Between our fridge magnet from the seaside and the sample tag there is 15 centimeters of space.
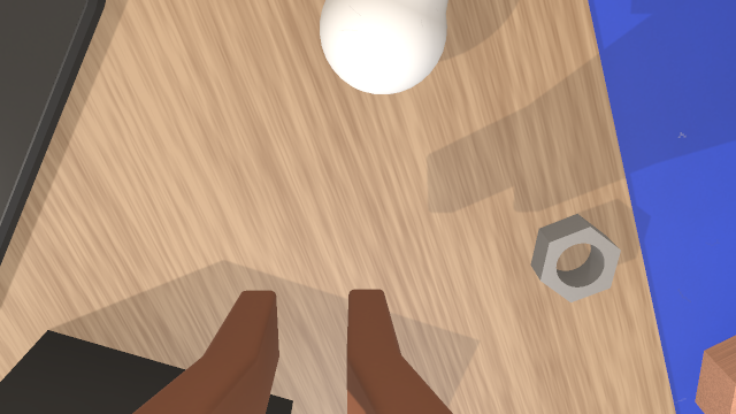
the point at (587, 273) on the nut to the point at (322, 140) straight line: 8.1 centimeters
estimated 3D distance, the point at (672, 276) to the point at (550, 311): 3.6 centimeters
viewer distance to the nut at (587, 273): 16.9 centimeters
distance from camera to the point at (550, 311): 17.8 centimeters
